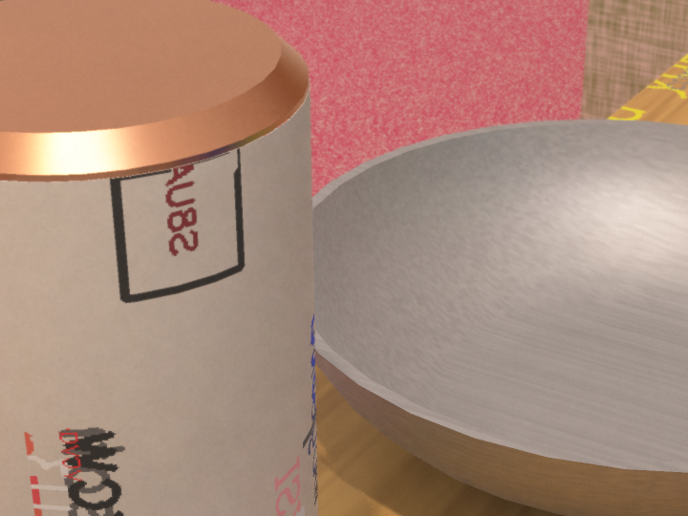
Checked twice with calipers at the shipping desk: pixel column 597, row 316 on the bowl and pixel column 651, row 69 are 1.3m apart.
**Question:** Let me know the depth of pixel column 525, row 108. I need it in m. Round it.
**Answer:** 2.11

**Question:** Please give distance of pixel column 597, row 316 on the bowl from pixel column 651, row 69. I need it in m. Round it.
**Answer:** 1.3

